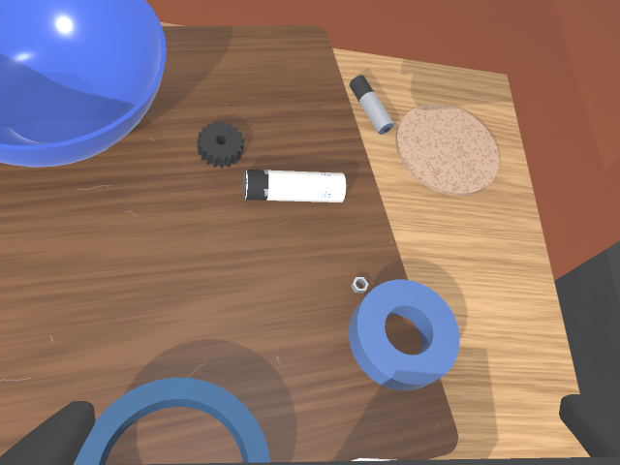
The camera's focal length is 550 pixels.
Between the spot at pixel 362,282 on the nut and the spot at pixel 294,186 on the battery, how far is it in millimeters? ~80 millimetres.
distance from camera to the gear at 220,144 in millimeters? ~389 millimetres.
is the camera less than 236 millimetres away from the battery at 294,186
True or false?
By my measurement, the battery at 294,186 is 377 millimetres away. False.
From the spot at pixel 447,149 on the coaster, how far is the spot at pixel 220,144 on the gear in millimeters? ~181 millimetres.
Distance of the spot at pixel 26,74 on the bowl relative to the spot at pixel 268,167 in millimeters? ~184 millimetres.
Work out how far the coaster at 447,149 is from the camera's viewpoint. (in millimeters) ~443 millimetres.
